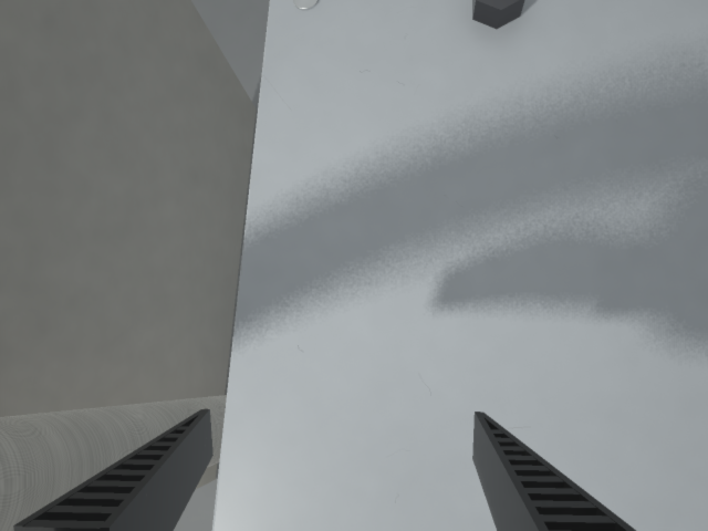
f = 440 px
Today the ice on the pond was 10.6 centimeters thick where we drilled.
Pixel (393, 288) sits 27 centimeters from the camera.
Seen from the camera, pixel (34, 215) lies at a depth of 53 centimeters.
